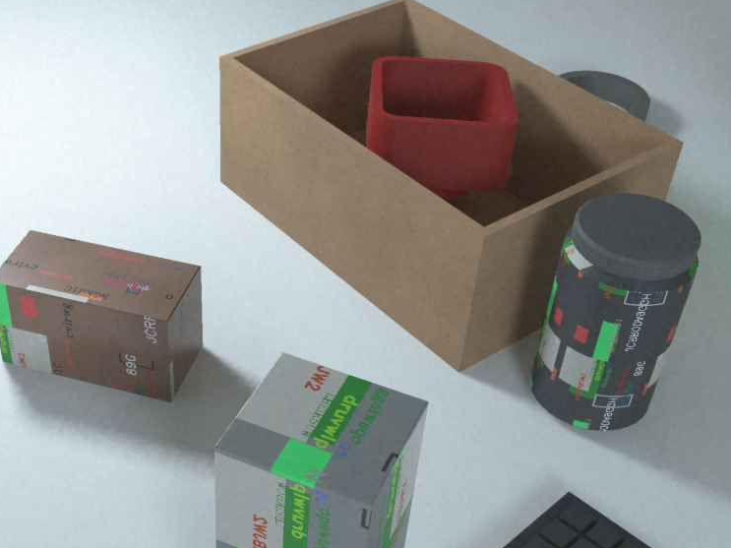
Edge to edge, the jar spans 79 mm.
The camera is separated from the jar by 678 mm.
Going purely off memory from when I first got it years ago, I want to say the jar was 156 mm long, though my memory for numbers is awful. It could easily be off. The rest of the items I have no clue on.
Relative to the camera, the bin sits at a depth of 806 mm.
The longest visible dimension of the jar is 158 mm.
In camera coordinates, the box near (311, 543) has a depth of 478 mm.
